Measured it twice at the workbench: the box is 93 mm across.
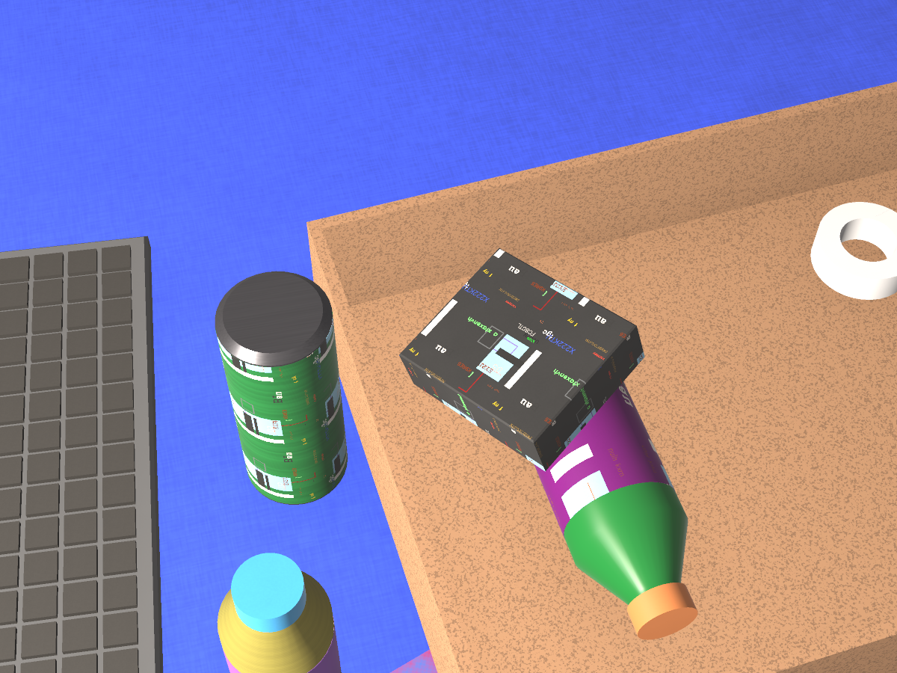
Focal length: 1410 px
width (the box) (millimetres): 93
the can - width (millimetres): 51
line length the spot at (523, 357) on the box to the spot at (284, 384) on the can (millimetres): 117
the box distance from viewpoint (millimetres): 670
